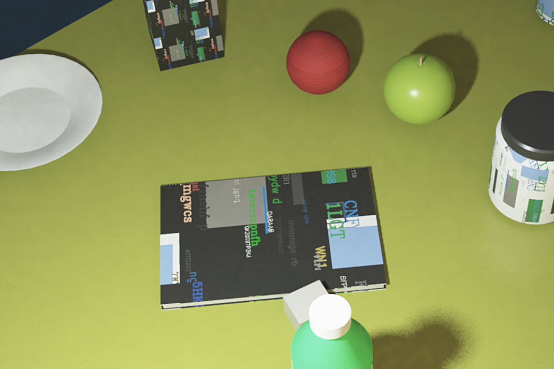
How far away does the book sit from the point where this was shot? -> Around 103 cm
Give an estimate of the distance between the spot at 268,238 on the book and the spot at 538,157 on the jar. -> Around 26 cm
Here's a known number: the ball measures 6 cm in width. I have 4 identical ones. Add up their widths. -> 24 cm
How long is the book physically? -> Around 19 cm
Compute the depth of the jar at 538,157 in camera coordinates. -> Around 90 cm
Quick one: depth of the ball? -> Around 103 cm
